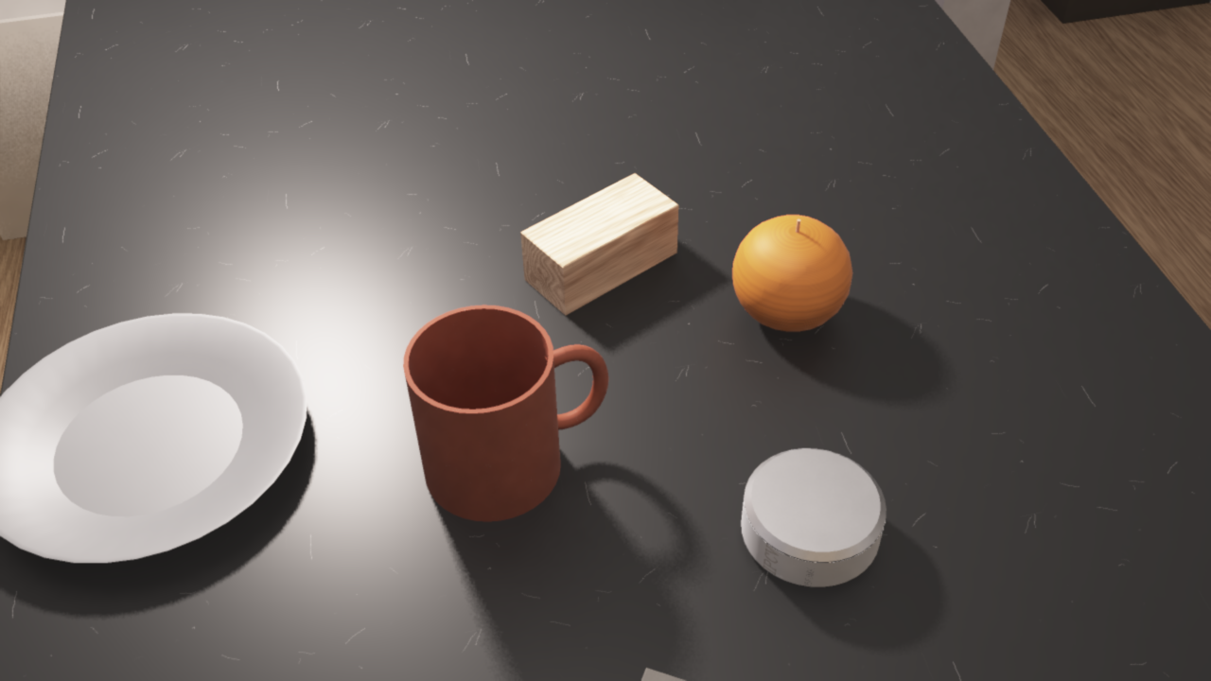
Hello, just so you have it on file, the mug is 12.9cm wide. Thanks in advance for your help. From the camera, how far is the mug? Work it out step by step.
Actual size = 12.9 cm (as stated)
Edge pixels: (404, 370), (559, 450)
Size in the image = √((559 - 404)² + (450 - 370)²) = 174 px
Focal length ≈ 1200 px
Distance = focal length × actual size / size in the image = 1200 × 12.9 / 174 = 89.0 cm
